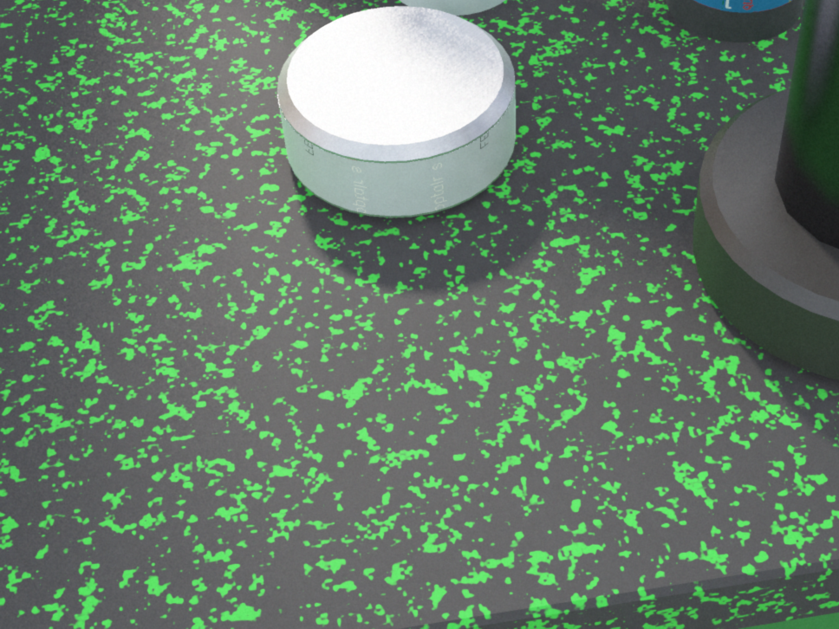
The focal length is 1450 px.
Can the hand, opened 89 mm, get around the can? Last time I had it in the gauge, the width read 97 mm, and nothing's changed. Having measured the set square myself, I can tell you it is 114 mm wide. no
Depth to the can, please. approximately 591 mm
